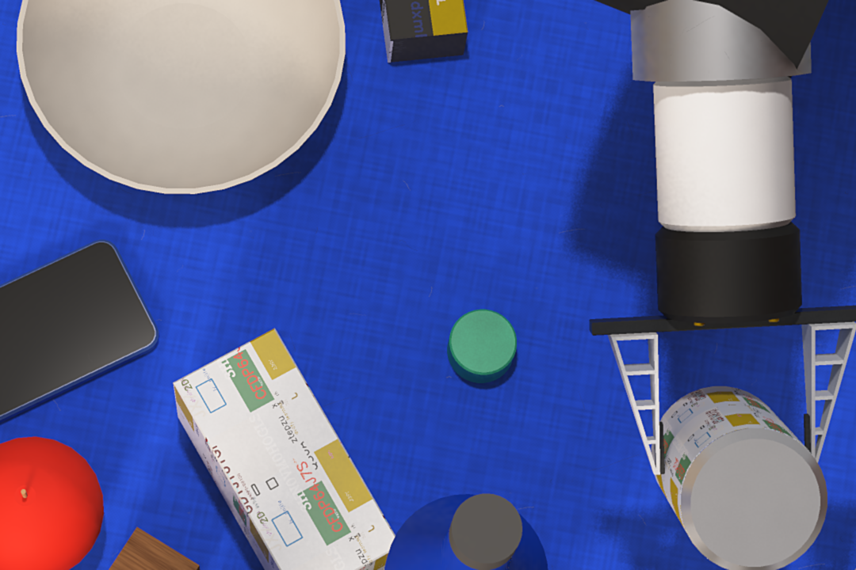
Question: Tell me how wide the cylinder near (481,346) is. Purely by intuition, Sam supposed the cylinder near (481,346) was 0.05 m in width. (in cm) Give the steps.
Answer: Distance: about 142.2 cm
Opposite edges: (450, 335), (512, 356)
Size in pixels = sqrt((512 - 450)^2 + (356 - 335)^2) = 65 px
Focal length: about 2630 px
Real size = distance * size in pixels / focal length = 142.2 * 65 / 2630 = 3.5 cm
